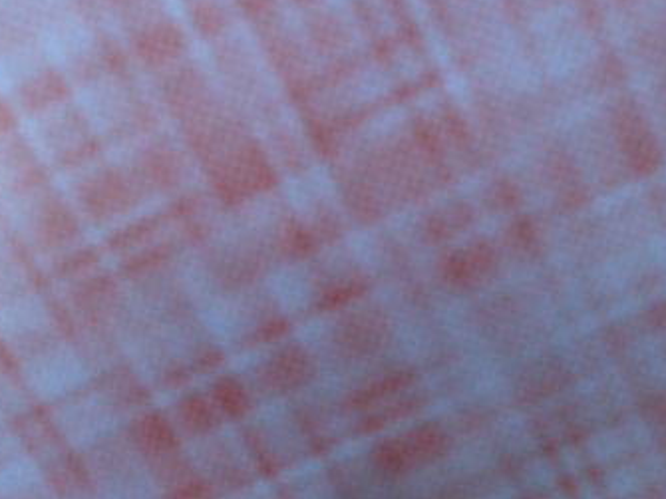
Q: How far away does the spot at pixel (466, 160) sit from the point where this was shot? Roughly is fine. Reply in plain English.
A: 5 inches from the camera.
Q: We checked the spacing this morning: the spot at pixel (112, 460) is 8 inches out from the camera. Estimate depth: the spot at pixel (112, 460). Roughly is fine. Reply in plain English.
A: That's 8 inches.
